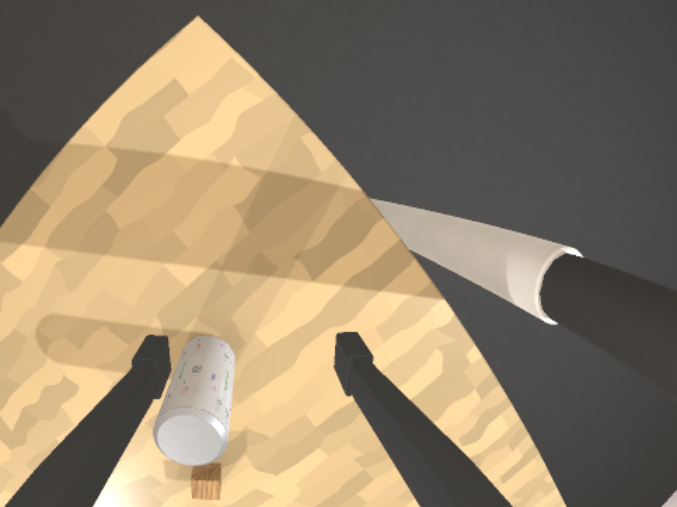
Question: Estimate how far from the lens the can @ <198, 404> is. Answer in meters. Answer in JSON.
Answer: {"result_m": 0.238}

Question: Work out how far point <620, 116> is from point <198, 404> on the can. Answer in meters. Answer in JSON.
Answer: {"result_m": 2.063}

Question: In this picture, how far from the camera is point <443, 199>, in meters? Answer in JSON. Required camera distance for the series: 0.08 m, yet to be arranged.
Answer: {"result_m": 1.369}

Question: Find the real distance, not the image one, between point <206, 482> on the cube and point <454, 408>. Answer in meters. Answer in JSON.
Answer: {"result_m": 0.293}

